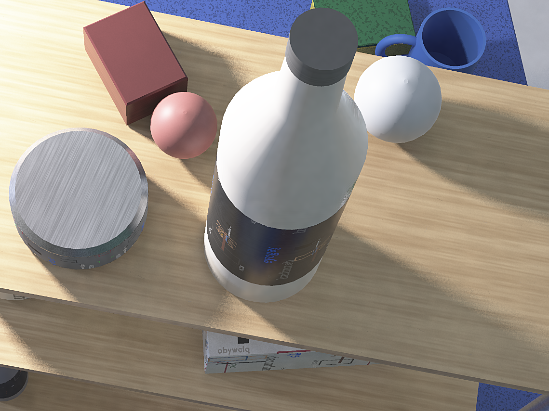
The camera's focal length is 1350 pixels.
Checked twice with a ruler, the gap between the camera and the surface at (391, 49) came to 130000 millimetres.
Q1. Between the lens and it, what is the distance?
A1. It looks closer to 1452 millimetres, so I'd double-check that 130000 millimetres.

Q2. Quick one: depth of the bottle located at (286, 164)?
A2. The camera is 658 millimetres from the bottle located at (286, 164).

